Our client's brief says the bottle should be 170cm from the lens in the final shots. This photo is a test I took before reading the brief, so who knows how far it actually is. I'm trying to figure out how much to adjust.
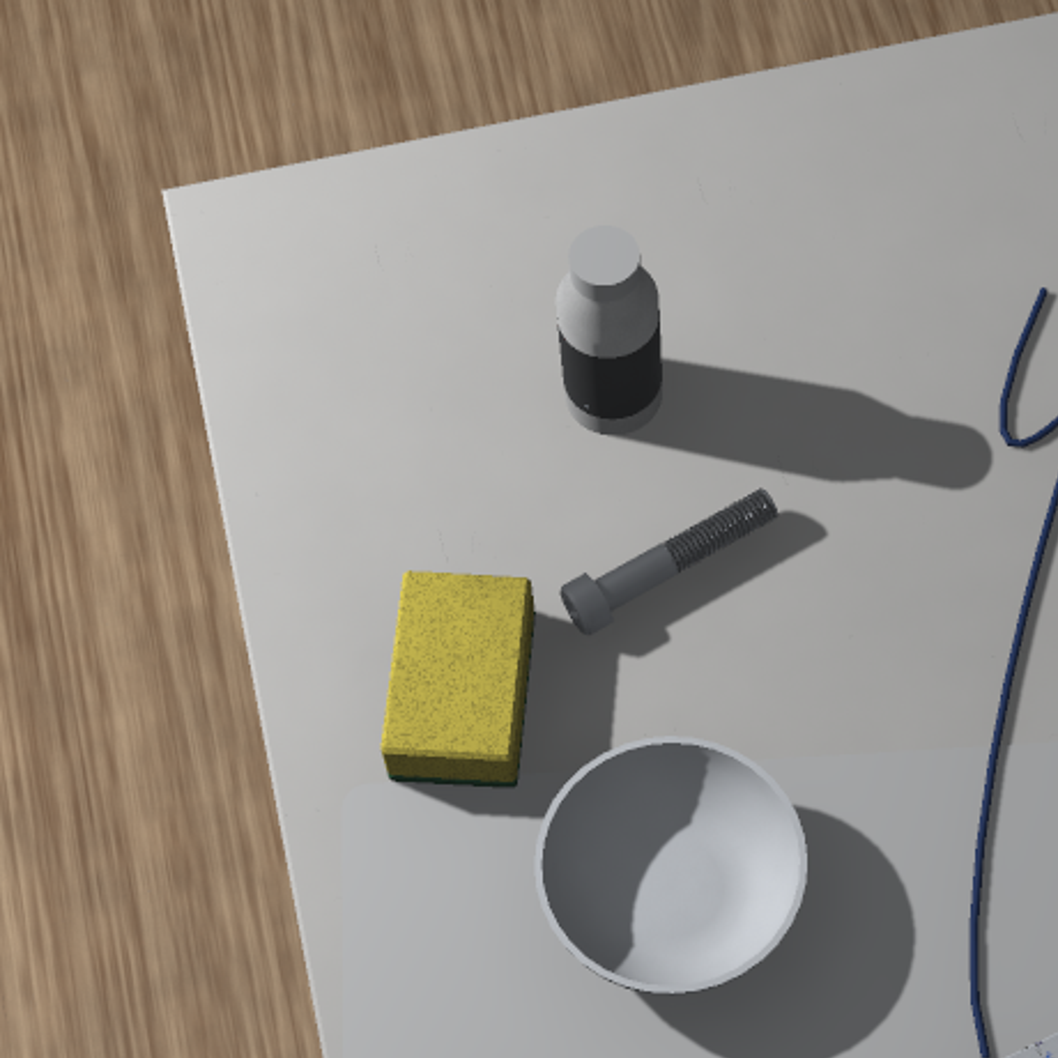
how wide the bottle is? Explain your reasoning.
Distance from the camera ~ 122.7 cm
Edge pixels: (560, 332), (659, 327)
Apparent span = sqrt((659 - 560)**2 + (332 - 327)**2) = 99 px
Focal length ~ 2860 px
True span = distance from the camera * apparent span / focal length = 122.7 * 99 / 2860 = 4.2 cm
